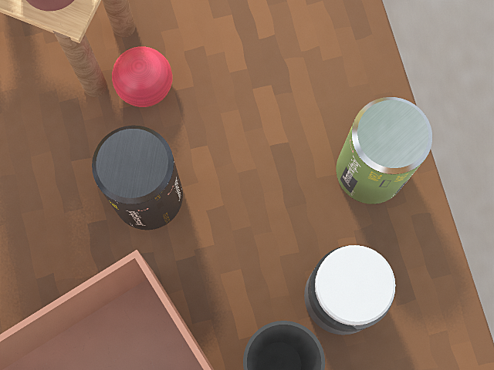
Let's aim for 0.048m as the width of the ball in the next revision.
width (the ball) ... 0.055m
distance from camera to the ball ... 0.758m
